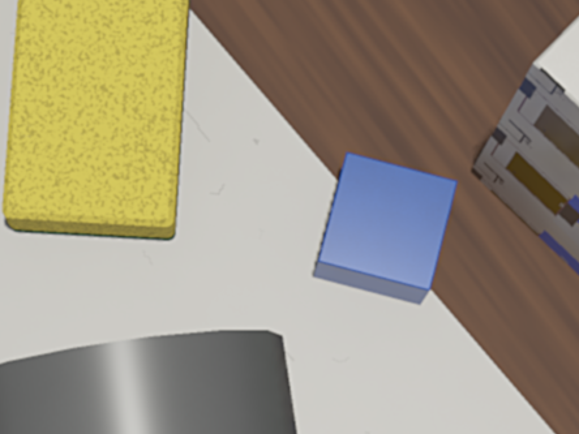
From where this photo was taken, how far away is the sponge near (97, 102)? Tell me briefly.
The distance between the lens and the sponge near (97, 102) is 78.5cm.

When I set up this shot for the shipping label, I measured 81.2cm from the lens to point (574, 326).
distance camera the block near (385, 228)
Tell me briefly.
The distance between the lens and the block near (385, 228) is 77.6cm.

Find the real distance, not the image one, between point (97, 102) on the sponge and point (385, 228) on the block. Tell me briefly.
The straight-line distance between point (97, 102) on the sponge and point (385, 228) on the block is 10.7cm.

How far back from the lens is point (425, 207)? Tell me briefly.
The distance from the camera to point (425, 207) is 77.7cm.

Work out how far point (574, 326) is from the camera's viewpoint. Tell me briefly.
The range from the camera to point (574, 326) is 81.2cm.

